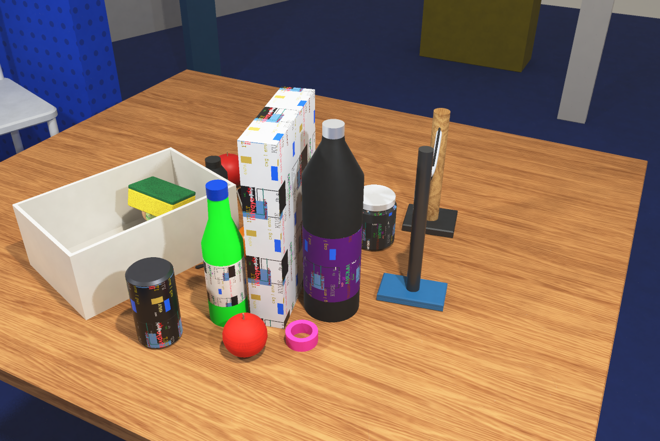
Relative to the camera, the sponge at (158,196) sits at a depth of 109.3 centimetres.
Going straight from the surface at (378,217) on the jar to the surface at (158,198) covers 37.5 centimetres.
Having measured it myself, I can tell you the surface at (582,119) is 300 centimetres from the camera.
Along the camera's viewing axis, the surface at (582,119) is 300 centimetres out.
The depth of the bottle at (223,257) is 88.9 centimetres.
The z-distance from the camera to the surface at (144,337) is 90.7 centimetres.
